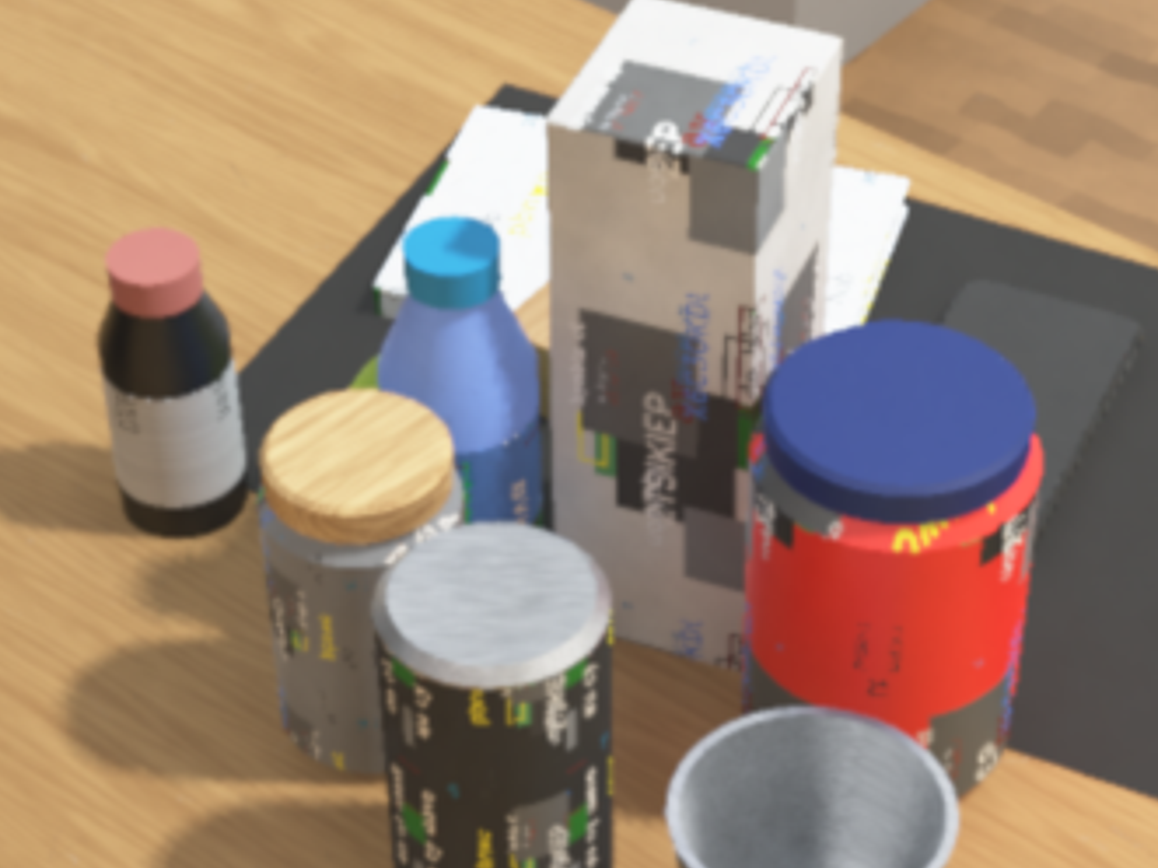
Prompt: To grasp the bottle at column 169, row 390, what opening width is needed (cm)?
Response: 4 cm

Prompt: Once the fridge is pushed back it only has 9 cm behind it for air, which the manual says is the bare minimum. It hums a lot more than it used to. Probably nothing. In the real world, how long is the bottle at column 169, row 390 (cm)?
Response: 11 cm

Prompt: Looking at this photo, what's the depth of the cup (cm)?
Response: 91 cm

